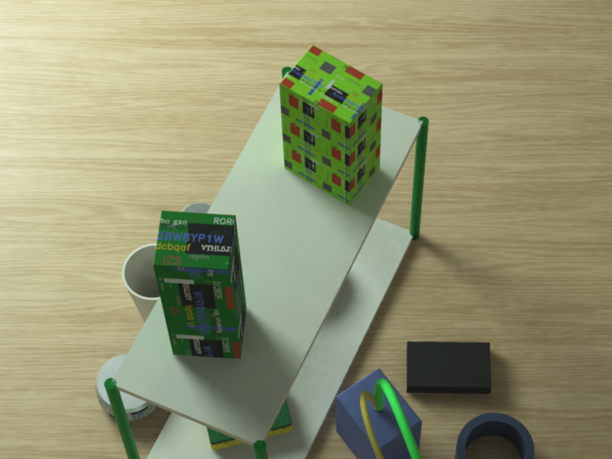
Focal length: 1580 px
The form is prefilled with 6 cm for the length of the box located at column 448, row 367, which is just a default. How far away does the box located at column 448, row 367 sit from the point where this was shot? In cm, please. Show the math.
Actual size ≈ 11.0 cm
Edge pixels: (406, 367), (490, 368)
Size in the image = √((490 - 406)² + (368 - 367)²) = 84 px
Depth = focal length · actual size / size in the image = 1580 · 11.0 / 84 = 206.9 cm
